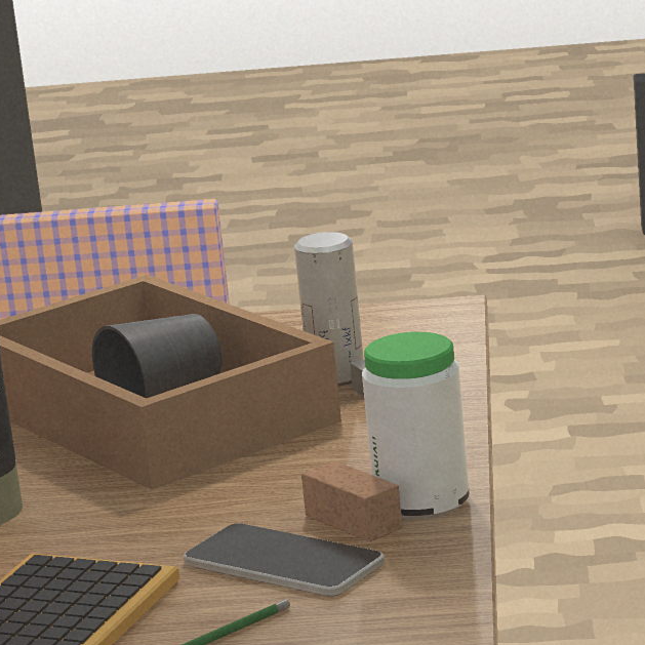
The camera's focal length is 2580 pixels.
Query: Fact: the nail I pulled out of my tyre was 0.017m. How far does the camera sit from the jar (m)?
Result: Roughly 2.03m
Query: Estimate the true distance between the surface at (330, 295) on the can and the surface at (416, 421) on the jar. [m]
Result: Roughly 0.33m
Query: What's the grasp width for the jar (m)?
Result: Roughly 0.08m
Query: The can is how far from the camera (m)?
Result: Roughly 2.33m
